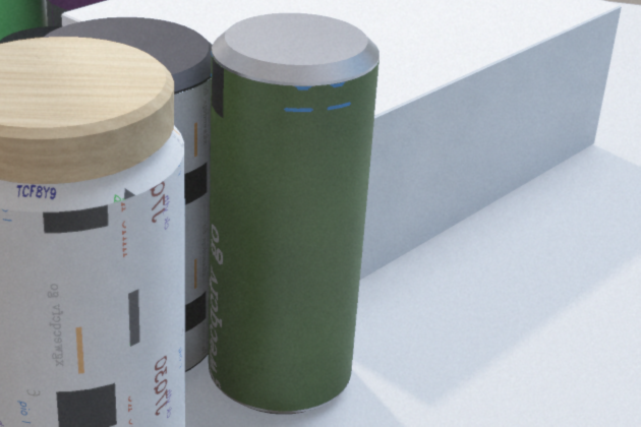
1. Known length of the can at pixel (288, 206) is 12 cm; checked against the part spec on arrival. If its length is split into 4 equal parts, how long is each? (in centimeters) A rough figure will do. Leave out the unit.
3
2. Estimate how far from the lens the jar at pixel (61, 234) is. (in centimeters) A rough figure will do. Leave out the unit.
23
